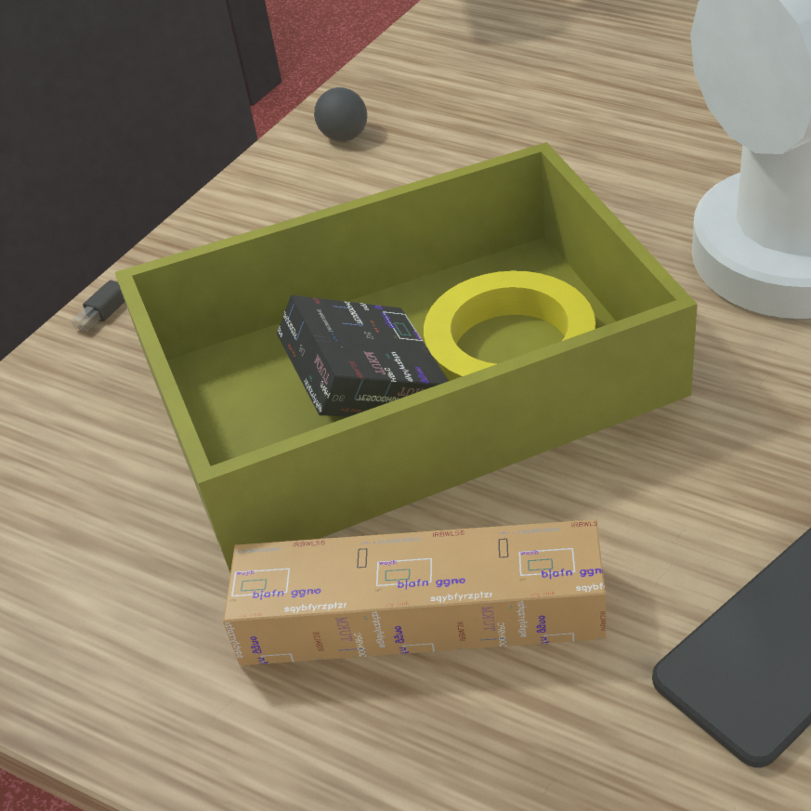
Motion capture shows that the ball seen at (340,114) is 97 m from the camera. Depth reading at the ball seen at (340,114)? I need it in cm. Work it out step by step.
97 m can't be right, so I'll go by the picture.
Real size ≈ 4.1 cm
Edge pixels: (321, 95), (359, 133)
Size in the image = sqrt((359 - 321)^2 + (133 - 95)^2) = 54 px
Focal length ≈ 1220 px
Depth = focal length * real size / size in the image = 1220 * 4.1 / 54 = 92.6 cm
